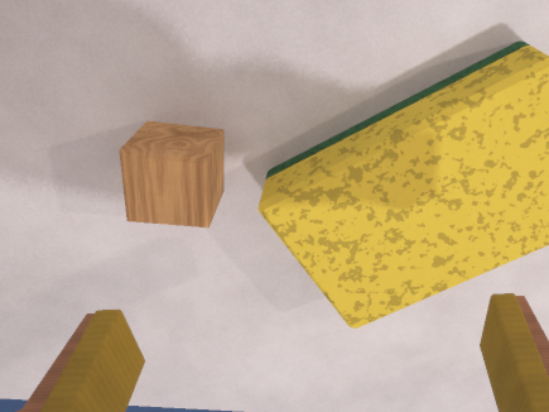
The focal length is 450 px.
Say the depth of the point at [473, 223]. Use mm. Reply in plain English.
Seen from the camera, the point at [473, 223] lies at a depth of 147 mm.
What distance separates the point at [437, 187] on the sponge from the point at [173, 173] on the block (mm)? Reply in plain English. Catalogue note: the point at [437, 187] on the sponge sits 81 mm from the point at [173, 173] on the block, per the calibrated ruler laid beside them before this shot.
The distance from the point at [437, 187] on the sponge to the point at [173, 173] on the block is 81 mm.
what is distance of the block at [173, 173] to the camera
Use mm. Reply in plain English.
The z-distance from the camera to the block at [173, 173] is 143 mm.
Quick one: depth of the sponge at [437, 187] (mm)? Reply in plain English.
The distance from the camera to the sponge at [437, 187] is 136 mm.
